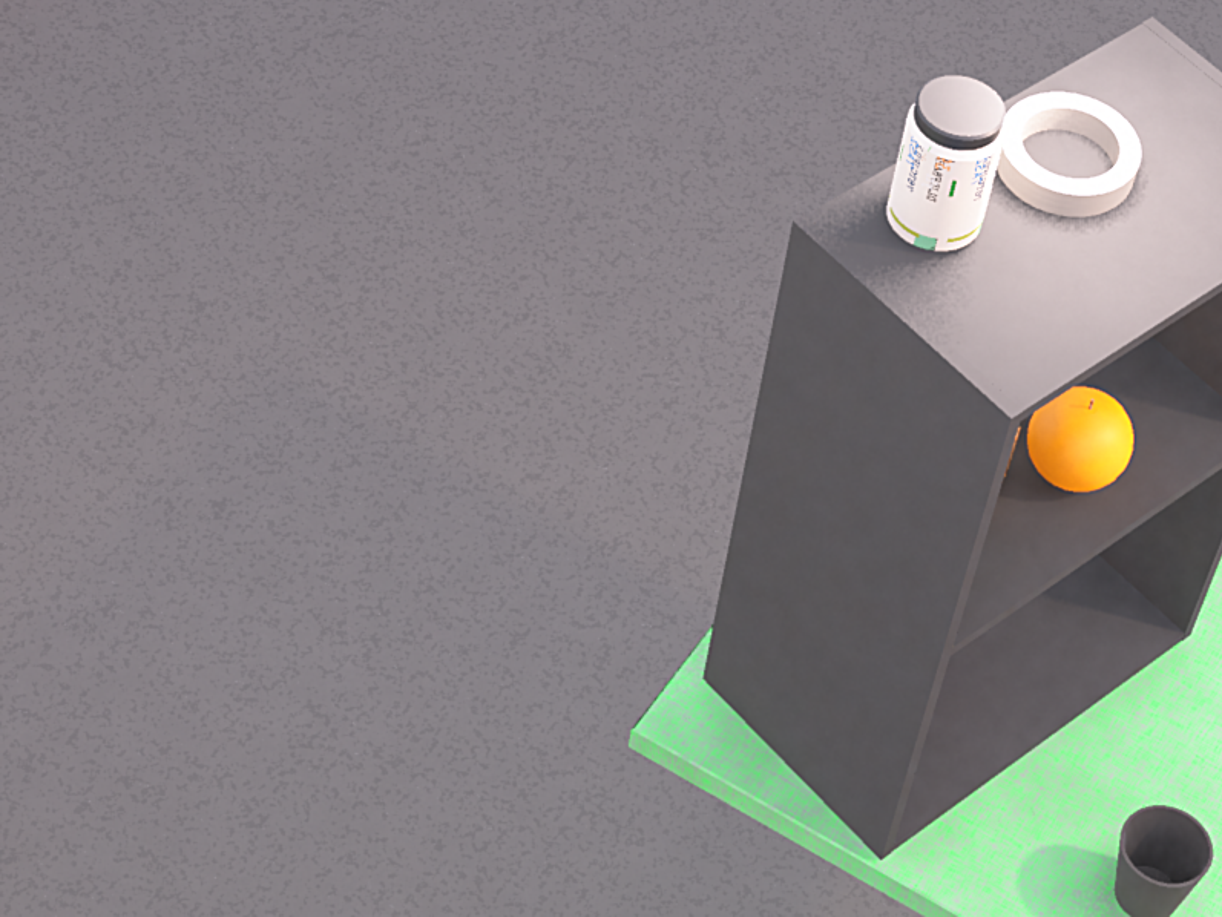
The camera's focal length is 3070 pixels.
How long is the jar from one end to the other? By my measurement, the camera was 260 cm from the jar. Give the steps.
Depth ≈ 260.0 cm (as stated)
Endpoints: (925, 247), (968, 77)
Apparent size = √((968 − 925)² + (247 − 77)²) = 175 px
Physical size = depth × apparent size ÷ focal length = 260.0 × 175 ÷ 3070 = 14.8 cm
